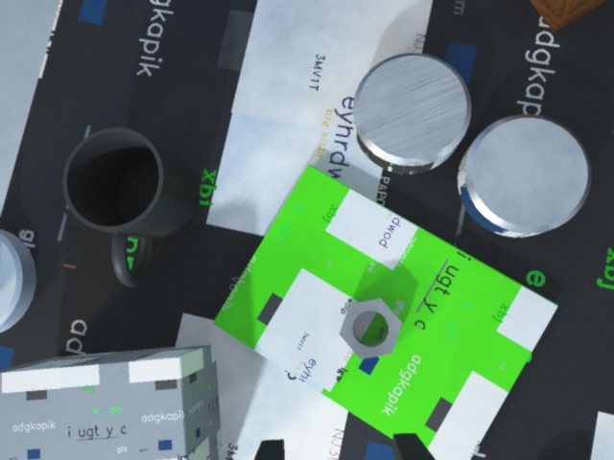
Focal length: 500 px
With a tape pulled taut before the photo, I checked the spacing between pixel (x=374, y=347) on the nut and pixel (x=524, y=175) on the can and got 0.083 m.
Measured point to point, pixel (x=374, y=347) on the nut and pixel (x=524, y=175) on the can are 0.083 m apart.
